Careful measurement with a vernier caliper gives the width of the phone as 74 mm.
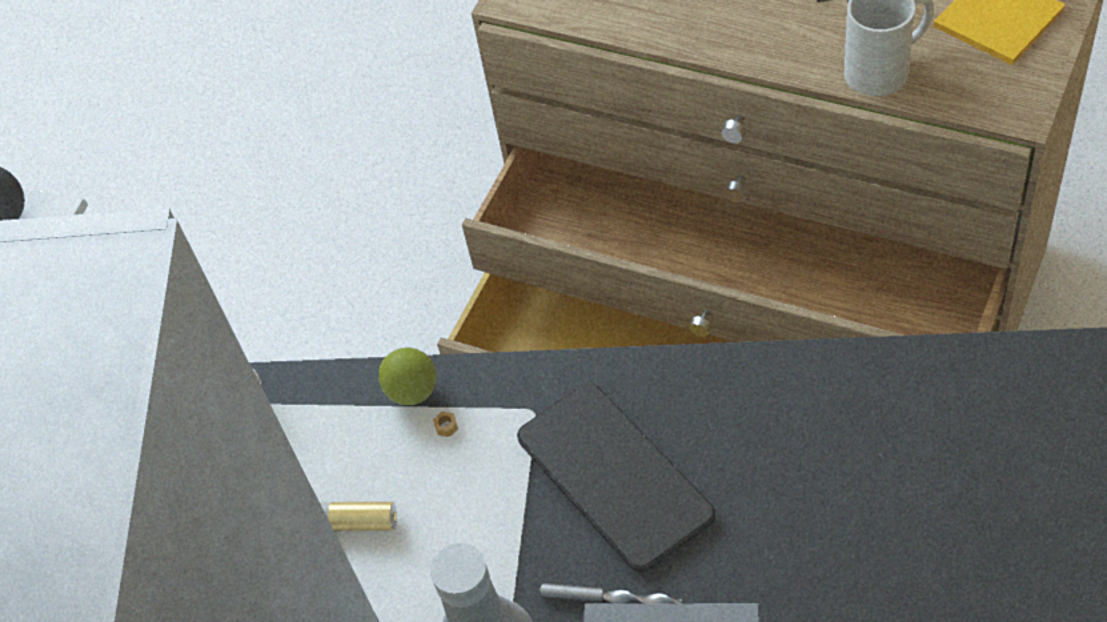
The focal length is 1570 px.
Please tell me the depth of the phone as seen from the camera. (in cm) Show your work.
Real size ≈ 7.4 cm (as stated)
Edge pixels: (578, 510), (652, 443)
Size in the image = √((652 - 578)² + (510 - 443)²) = 100 px
Depth = focal length × real size / size in the image = 1570 × 7.4 / 100 = 116.2 cm
